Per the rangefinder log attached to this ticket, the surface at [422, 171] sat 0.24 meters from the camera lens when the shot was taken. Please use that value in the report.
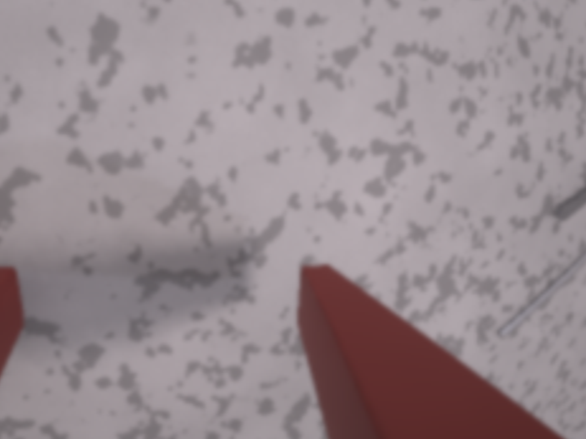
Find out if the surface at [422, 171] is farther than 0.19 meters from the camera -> yep
